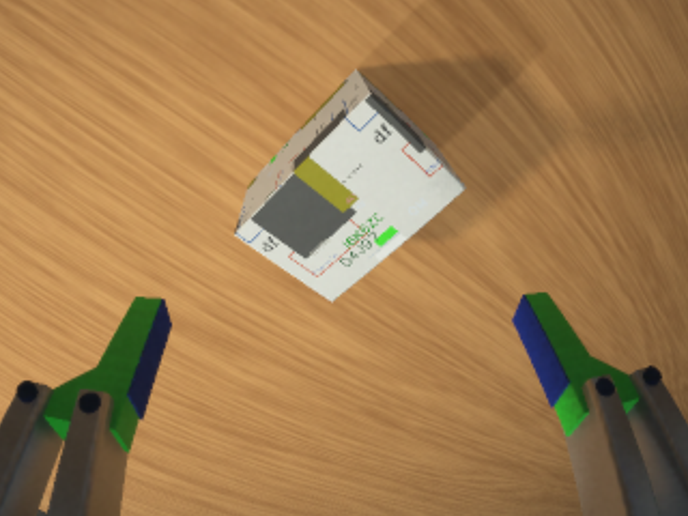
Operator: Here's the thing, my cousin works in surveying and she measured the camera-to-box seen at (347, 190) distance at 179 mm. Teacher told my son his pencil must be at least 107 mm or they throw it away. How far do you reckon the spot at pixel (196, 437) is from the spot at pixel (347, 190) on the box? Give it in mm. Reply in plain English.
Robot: The straight-line distance between the spot at pixel (347, 190) on the box and the spot at pixel (196, 437) is 355 mm.
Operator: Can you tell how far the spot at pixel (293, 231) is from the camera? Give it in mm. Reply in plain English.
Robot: Relative to the camera, the spot at pixel (293, 231) sits at a depth of 190 mm.
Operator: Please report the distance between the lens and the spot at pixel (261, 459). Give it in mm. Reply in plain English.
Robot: The spot at pixel (261, 459) has a depth from the camera of 434 mm.
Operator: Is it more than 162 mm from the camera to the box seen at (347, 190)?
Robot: yes
